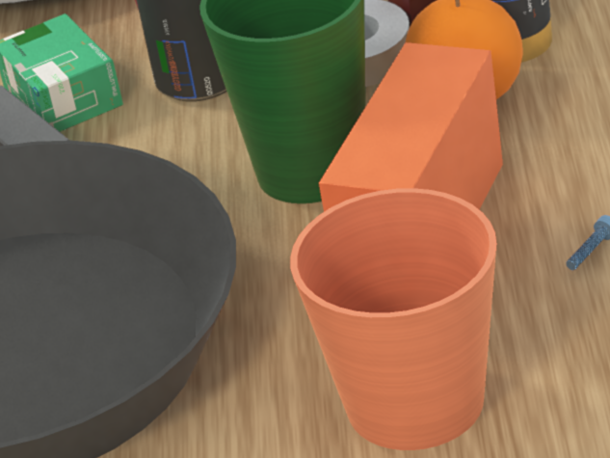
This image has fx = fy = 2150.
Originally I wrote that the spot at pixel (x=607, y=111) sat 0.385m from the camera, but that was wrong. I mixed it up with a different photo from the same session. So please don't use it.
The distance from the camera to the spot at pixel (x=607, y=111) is 1.166m.
